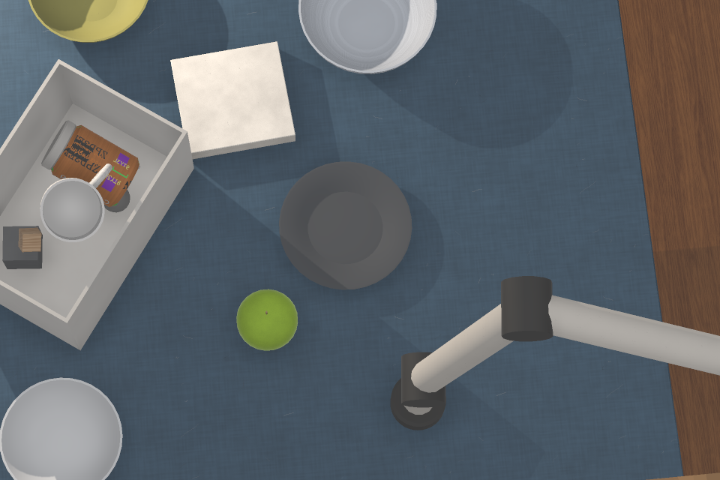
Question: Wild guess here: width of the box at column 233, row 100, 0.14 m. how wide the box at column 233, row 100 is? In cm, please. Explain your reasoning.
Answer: Distance ~ 307.2 cm
Endpoints: (179, 110), (287, 91)
Size in pixels = sqrt((287 - 179)**2 + (110 - 91)**2) = 110 px
Focal length ~ 2210 px
Physical size = distance * size in pixels / focal length = 307.2 * 110 / 2210 = 15.3 cm
